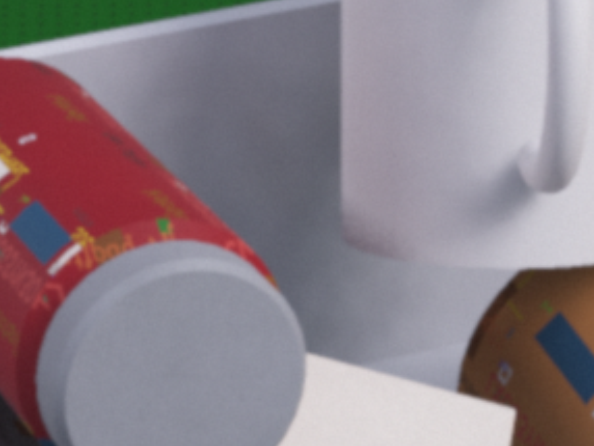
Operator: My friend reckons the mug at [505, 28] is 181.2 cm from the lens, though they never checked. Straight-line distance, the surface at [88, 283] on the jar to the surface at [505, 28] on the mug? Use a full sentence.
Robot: The segment joining the surface at [88, 283] on the jar and the surface at [505, 28] on the mug has a length of 12.8 cm.
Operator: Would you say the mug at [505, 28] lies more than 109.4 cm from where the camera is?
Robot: No
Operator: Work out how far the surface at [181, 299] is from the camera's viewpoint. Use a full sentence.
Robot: The camera sees the surface at [181, 299] at a depth of 77 cm.
